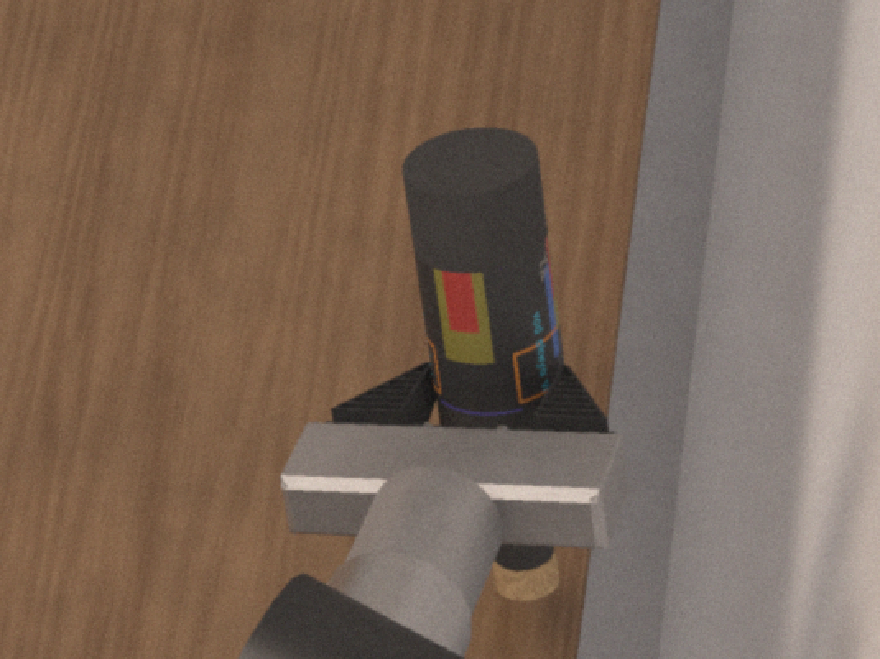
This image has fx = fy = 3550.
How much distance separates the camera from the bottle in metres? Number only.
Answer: 1.57
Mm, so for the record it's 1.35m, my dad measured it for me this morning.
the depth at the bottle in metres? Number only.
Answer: 1.35
